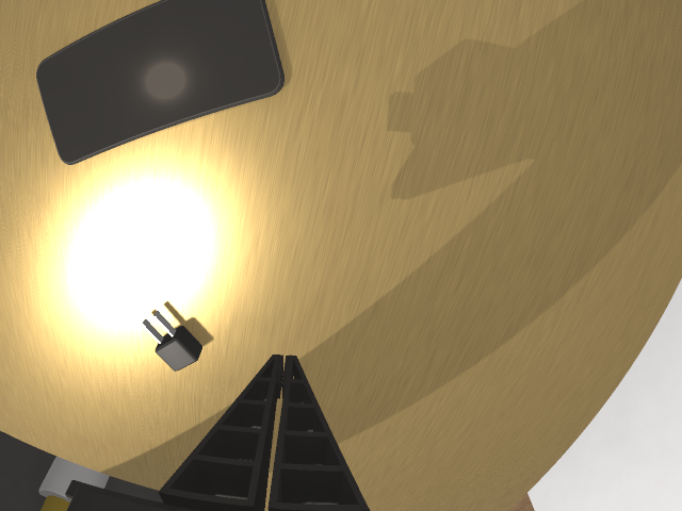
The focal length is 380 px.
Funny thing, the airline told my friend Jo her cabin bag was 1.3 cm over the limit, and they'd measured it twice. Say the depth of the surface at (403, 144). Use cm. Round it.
20
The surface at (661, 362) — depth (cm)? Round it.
31
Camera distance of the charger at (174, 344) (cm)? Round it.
23
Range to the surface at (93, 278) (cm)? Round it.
22
